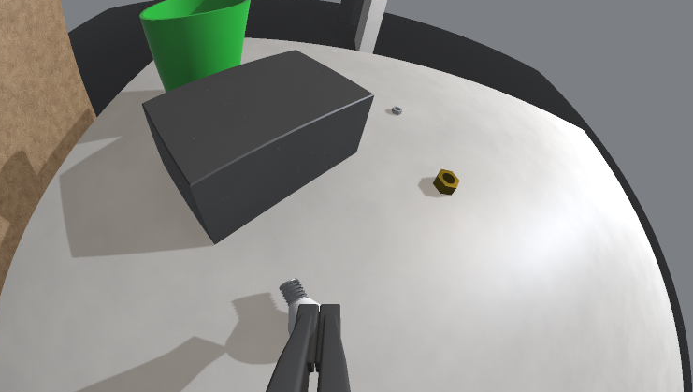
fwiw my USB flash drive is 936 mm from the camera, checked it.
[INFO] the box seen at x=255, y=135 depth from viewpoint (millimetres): 131
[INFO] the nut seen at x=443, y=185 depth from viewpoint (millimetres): 211
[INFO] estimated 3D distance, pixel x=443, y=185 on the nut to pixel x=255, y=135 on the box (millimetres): 152
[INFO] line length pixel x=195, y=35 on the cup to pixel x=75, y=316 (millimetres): 203
